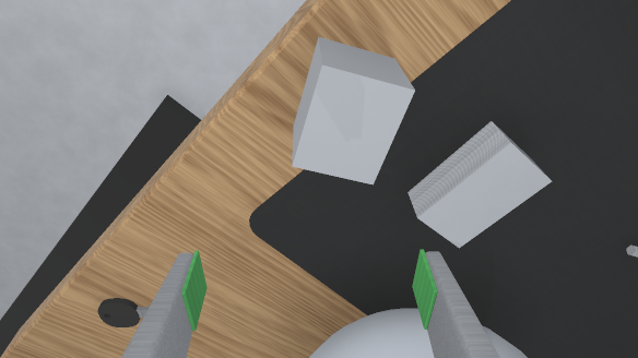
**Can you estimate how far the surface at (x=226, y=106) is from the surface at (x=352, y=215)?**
0.079m.

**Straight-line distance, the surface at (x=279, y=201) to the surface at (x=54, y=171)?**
1.012m.

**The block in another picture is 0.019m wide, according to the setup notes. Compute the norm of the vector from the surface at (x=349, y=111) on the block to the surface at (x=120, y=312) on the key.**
0.185m.

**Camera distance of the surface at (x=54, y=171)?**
0.97m.

